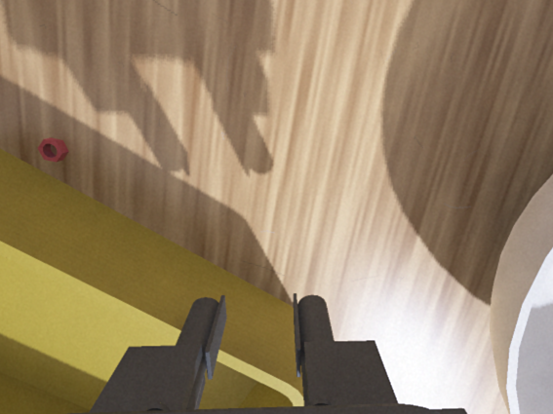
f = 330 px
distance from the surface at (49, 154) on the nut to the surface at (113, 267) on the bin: 67 mm
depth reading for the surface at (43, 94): 152 mm
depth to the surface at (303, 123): 151 mm
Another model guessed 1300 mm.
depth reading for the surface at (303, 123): 151 mm
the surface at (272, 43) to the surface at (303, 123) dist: 36 mm
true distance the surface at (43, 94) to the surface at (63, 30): 30 mm
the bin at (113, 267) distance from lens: 136 mm
